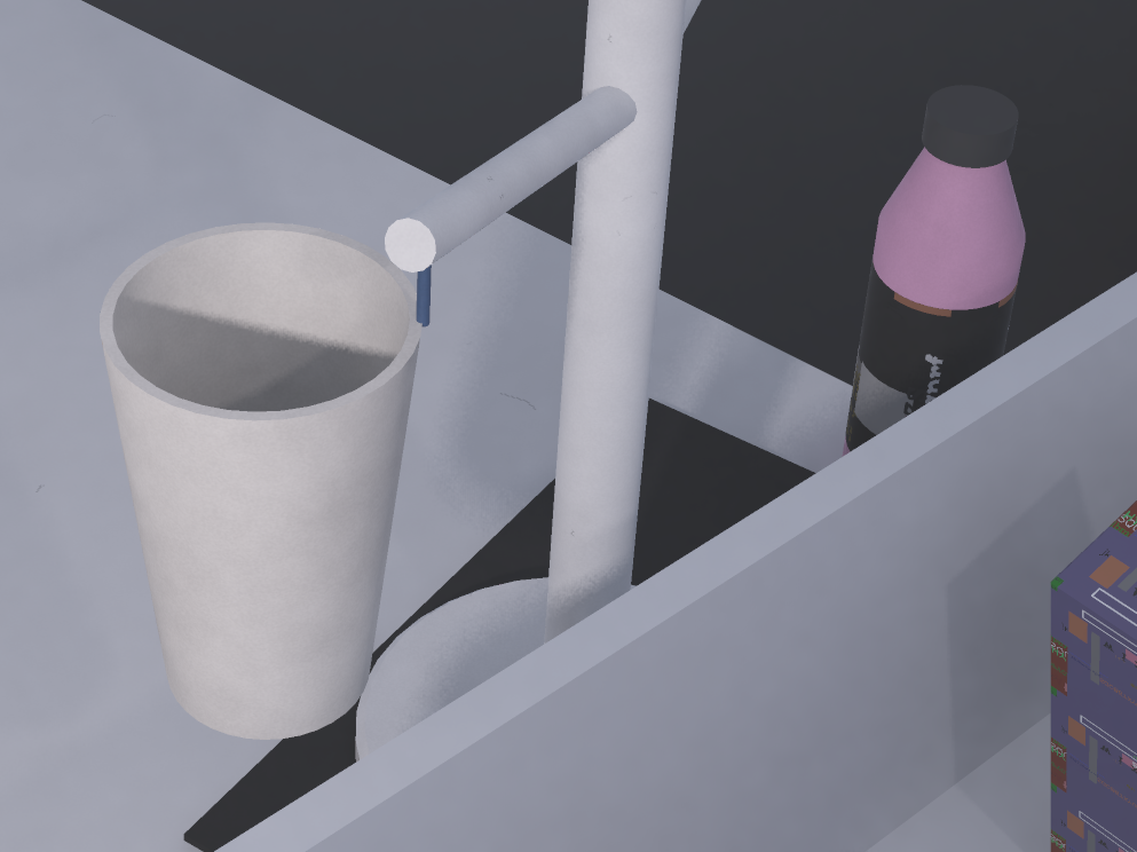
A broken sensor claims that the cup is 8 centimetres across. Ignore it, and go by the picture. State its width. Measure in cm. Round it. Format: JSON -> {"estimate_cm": 6}
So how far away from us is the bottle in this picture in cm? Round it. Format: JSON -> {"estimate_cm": 91}
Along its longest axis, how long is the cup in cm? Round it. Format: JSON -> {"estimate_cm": 13}
